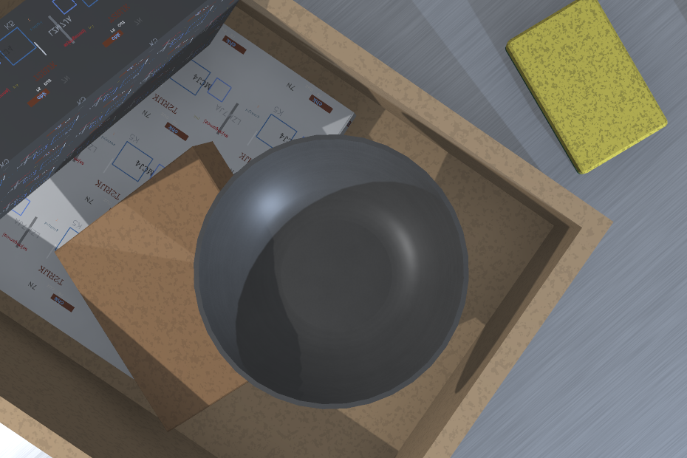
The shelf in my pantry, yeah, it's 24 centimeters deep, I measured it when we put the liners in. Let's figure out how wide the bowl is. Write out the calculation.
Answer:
Depth ≈ 76.3 cm
Edge pixels: (201, 228), (461, 315)
Apparent size = √((461 - 201)² + (315 - 228)²) = 274 px
Focal length ≈ 1280 px
Physical size = depth × apparent size / focal length = 76.3 × 274 / 1280 = 16.3 cm
